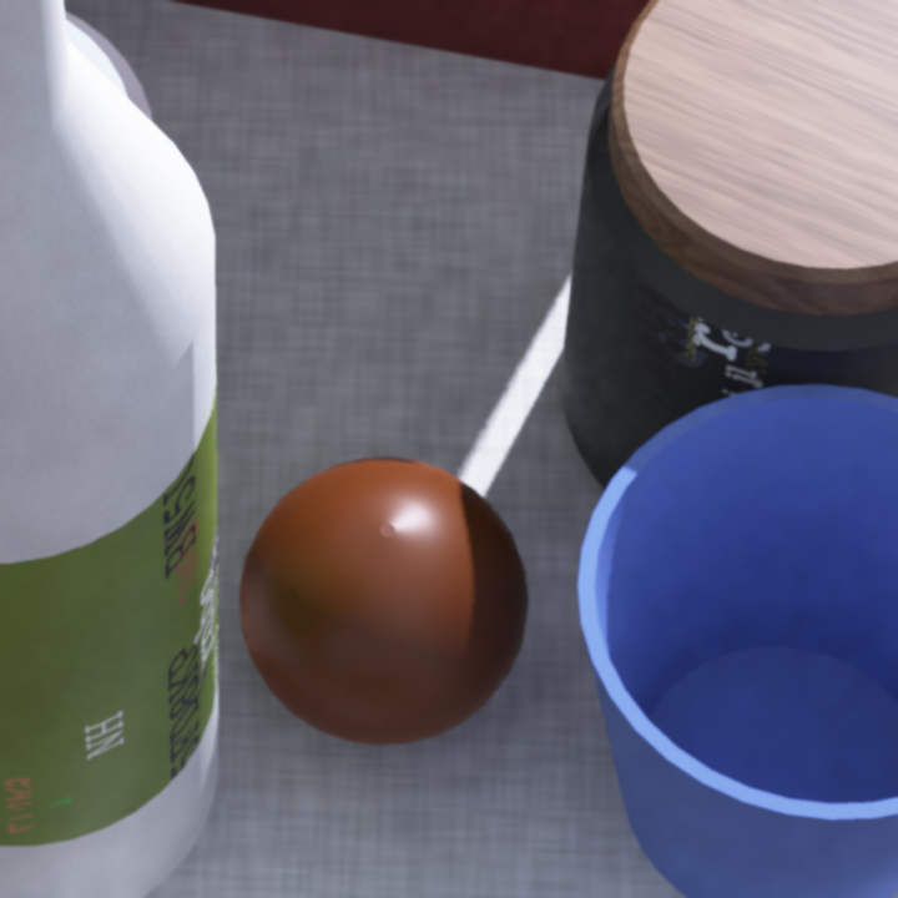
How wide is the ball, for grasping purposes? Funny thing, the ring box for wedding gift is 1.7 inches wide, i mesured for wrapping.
2.2 inches
